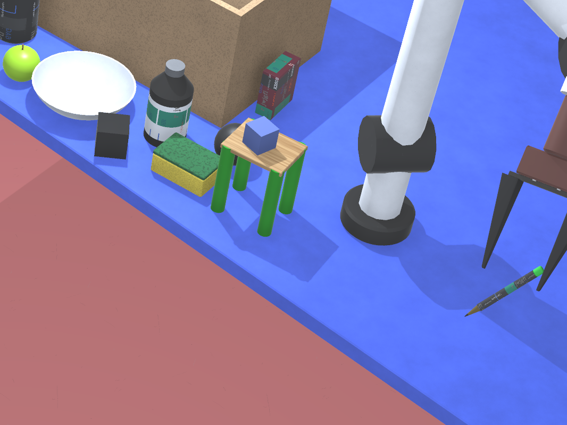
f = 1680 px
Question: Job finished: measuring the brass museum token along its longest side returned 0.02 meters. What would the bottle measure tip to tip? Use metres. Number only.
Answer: 0.13

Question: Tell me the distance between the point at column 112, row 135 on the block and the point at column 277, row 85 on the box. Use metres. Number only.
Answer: 0.29

